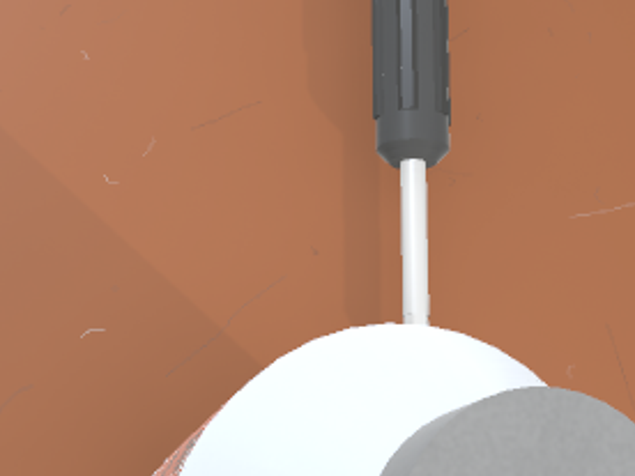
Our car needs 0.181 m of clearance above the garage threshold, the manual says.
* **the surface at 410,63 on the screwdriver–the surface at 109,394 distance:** 0.099 m
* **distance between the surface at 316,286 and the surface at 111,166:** 0.053 m
